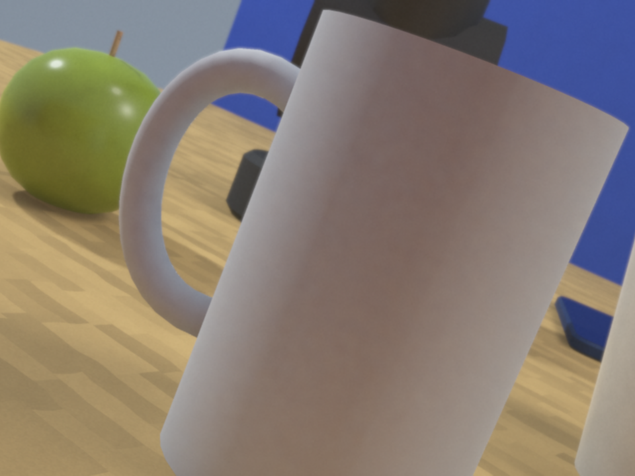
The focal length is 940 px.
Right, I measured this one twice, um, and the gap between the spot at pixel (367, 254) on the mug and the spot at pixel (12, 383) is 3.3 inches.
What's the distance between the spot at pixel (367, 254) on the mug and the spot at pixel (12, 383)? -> 3.3 inches
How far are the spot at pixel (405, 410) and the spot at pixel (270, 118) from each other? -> ~43.3 inches
